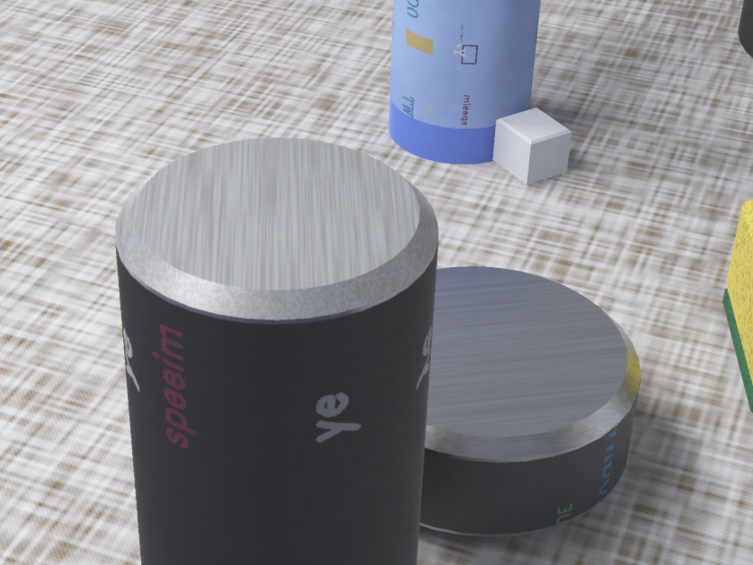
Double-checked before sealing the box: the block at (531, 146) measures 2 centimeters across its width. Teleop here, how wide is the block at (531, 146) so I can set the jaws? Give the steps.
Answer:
Physical size ≈ 2.0 cm (your figure)
So the width is 2.0 cm.
